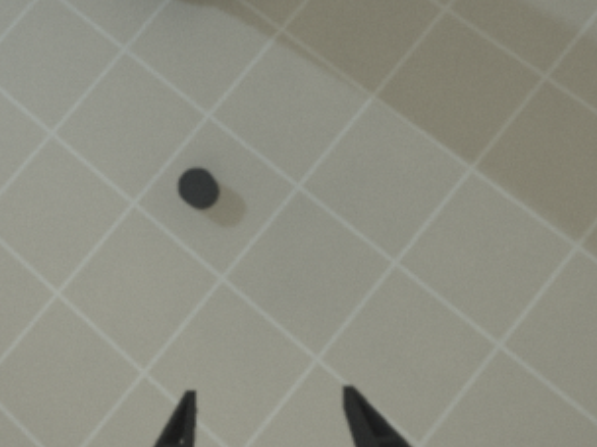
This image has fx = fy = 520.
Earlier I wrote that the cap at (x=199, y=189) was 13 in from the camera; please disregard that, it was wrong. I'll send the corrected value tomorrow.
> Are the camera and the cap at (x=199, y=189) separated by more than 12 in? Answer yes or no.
No.
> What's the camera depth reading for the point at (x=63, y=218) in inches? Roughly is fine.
10 in.
